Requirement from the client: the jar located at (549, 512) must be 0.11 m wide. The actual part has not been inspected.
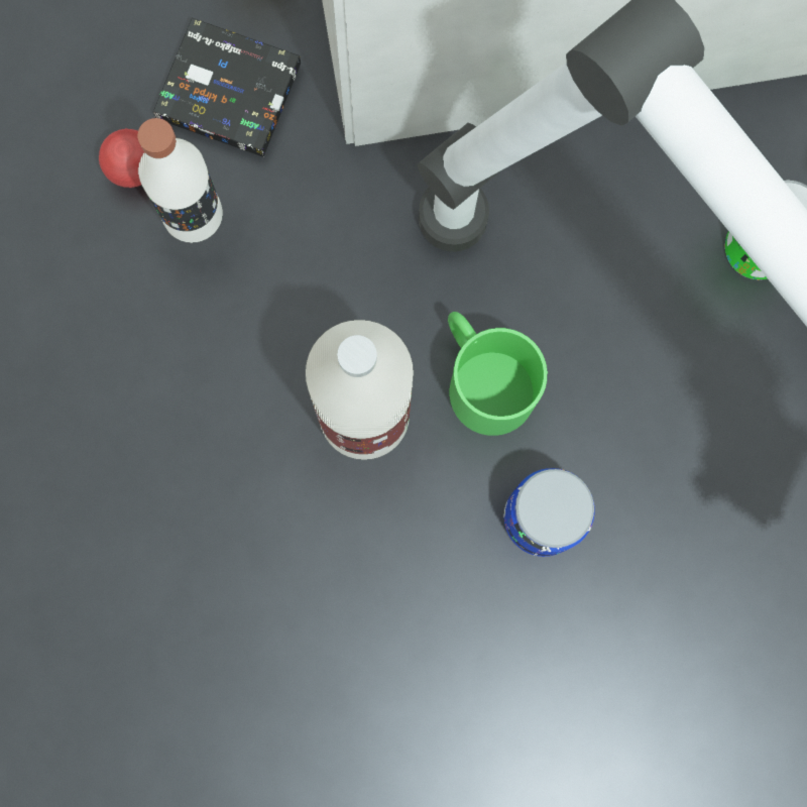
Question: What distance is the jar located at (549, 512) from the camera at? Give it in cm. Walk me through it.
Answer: Actual size ≈ 8.4 cm
Edges: (517, 545), (581, 481)
Apparent size = sqrt((581 - 517)^2 + (545 - 481)^2) = 91 px
Focal length ≈ 1460 px
Distance = focal length * actual size / apparent size = 1460 * 8.4 / 91 = 134.8 cm
